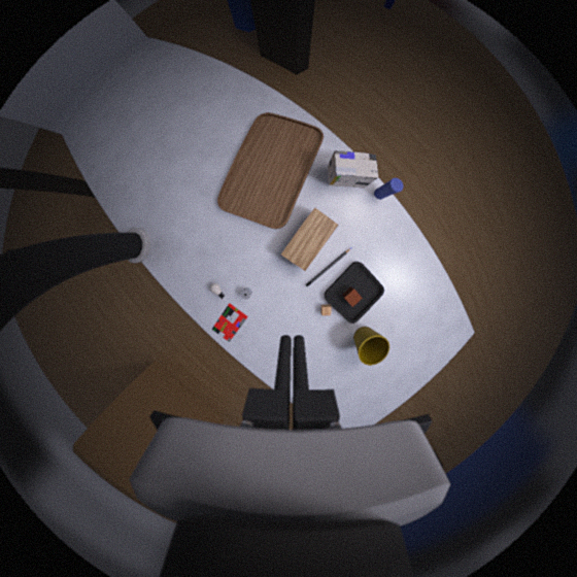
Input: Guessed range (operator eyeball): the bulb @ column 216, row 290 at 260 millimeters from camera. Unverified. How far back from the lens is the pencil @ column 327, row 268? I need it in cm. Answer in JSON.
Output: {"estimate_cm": 43.8}
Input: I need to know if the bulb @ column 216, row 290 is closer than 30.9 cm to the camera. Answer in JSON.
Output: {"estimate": false}
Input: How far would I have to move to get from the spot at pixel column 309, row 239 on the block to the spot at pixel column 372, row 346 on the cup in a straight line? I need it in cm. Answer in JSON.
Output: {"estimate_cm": 28.7}
